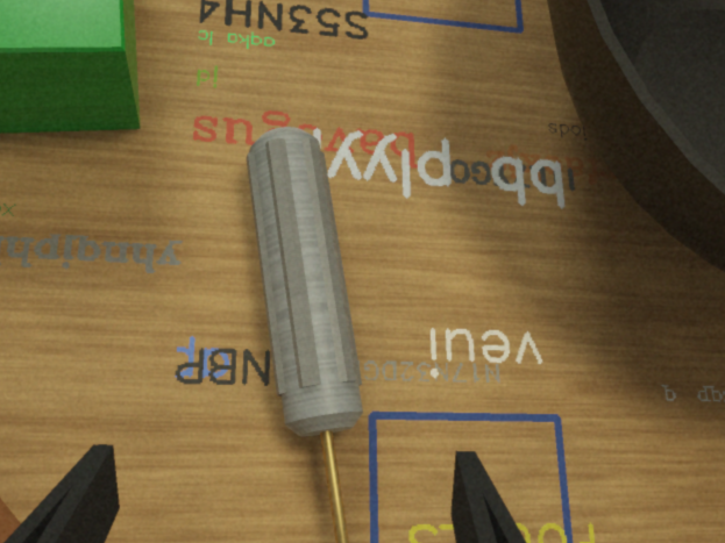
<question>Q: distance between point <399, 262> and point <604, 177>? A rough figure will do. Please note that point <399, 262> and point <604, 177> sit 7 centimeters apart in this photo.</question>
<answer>7 centimeters</answer>
